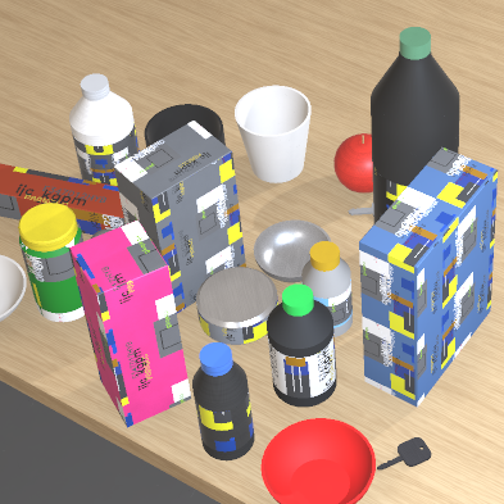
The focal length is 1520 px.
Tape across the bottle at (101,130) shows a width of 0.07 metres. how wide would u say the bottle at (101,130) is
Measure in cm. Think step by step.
Physical span ≈ 7.0 cm, as given
Answer: 7.0 cm
